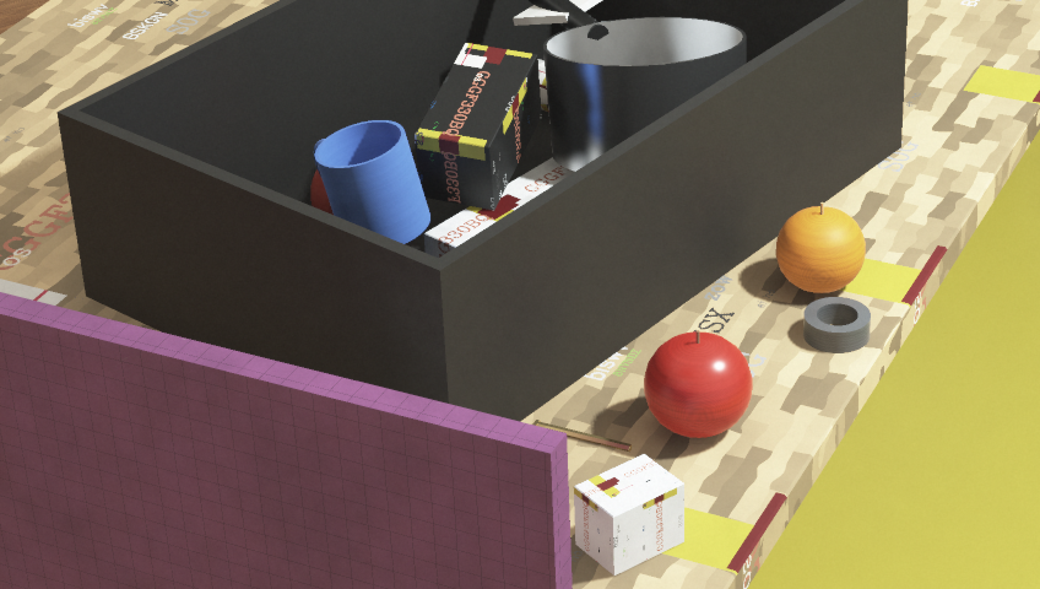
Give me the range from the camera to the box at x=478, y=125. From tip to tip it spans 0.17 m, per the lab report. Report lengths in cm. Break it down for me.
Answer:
Actual span = 17.0 cm, as given
Endpoints: (440, 199), (515, 51)
Span in the image = sqrt((515 - 440)^2 + (199 - 51)^2) = 166 px
Focal length: about 2470 px
Distance = focal length * actual span / span in the image = 2470 * 17.0 / 166 = 253.0 cm
